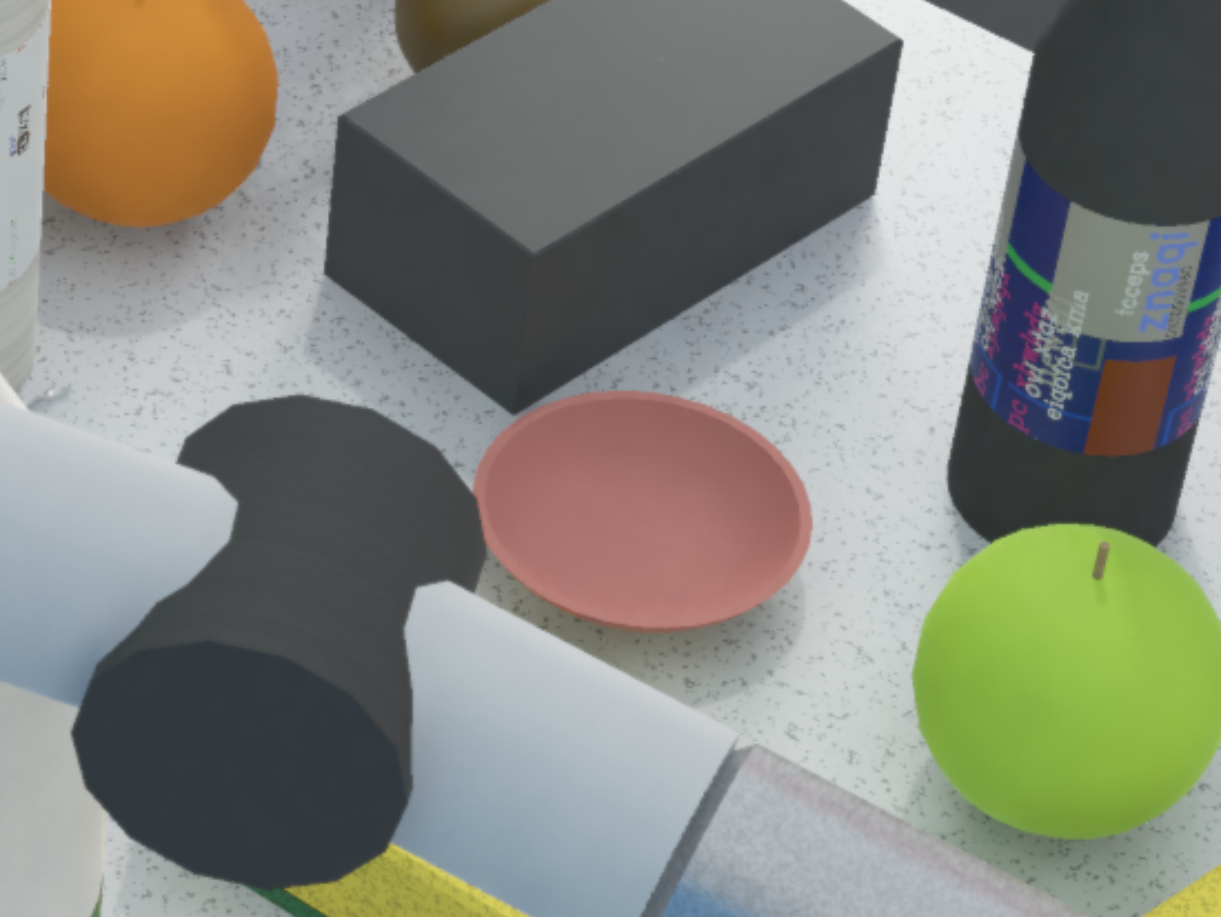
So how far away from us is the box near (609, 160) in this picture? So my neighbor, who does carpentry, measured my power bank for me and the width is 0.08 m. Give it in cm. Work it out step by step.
Real span ~ 8.8 cm
Opposite edges: (526, 14), (701, 300)
Span in pixels = sqrt((701 - 526)**2 + (300 - 14)**2) = 335 px
Focal length ~ 5100 px
Depth = focal length * real span / span in pixels = 5100 * 8.8 / 335 = 134.0 cm
